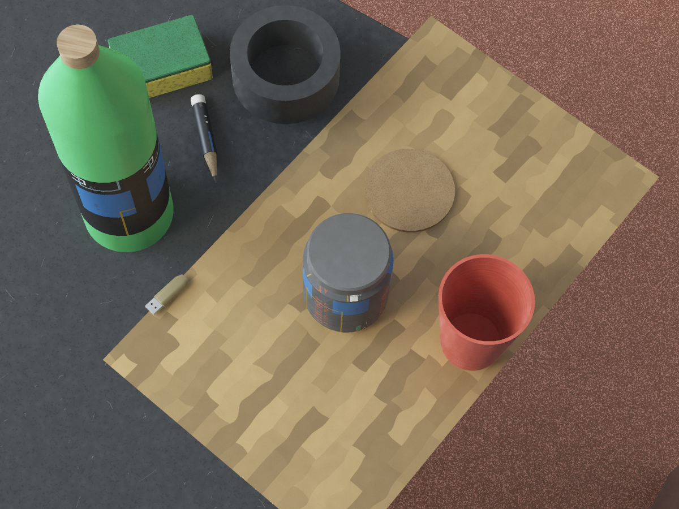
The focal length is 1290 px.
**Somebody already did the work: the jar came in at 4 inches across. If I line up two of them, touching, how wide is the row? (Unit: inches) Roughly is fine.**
8 inches

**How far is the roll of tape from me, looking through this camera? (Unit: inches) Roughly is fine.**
approximately 67 inches

